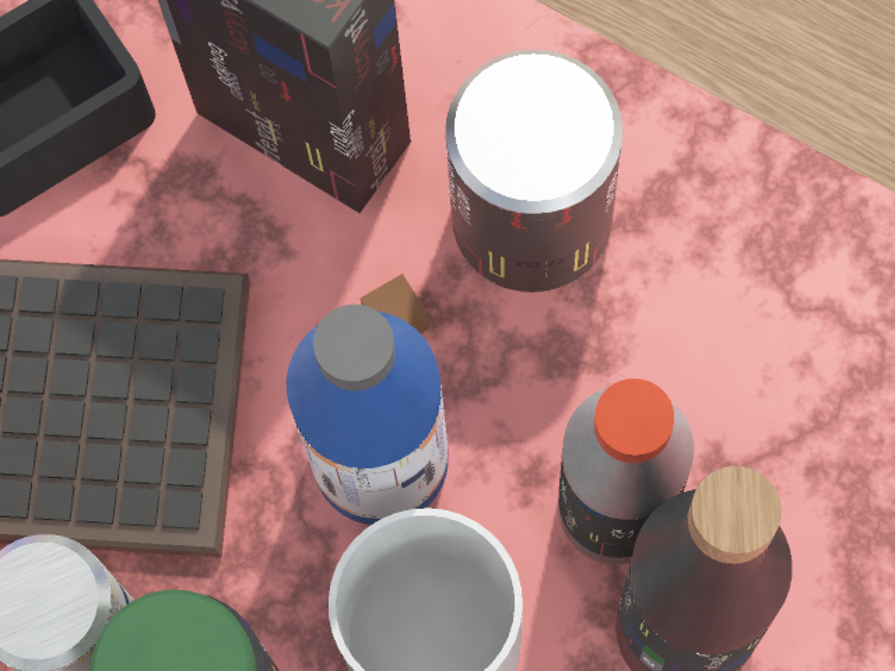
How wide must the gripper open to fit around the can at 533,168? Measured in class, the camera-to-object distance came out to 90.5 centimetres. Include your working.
Depth = 90.5 cm (given)
Edges: (448, 170), (617, 170)
Size in pixels = 617 − 448 = 169 px
Focal length ≈ 2180 px
True size = depth × size in pixels ÷ focal length = 90.5 × 169 ÷ 2180 = 7.0 cm
